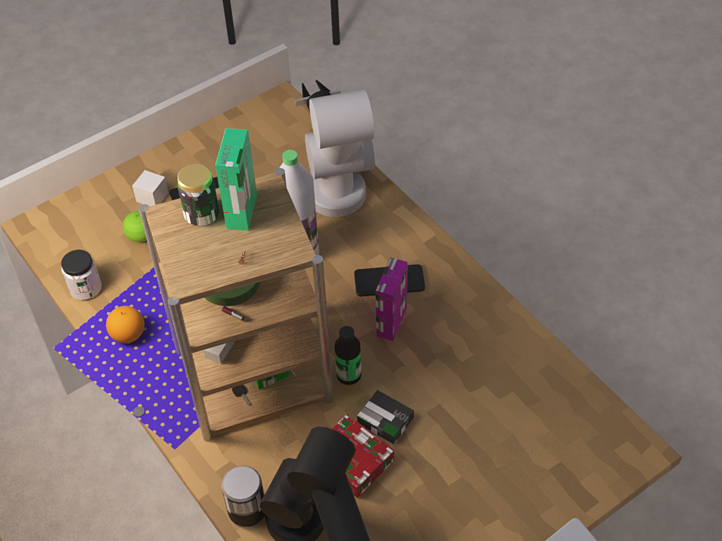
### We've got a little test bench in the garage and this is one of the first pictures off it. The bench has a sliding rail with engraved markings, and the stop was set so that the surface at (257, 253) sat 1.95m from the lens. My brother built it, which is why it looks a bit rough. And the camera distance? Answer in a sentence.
The range from the camera to the surface at (257, 253) is 1.95m.

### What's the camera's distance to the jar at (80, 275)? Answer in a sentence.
The z-distance from the camera to the jar at (80, 275) is 2.4m.

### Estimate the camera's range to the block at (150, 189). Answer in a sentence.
The depth of the block at (150, 189) is 2.6m.

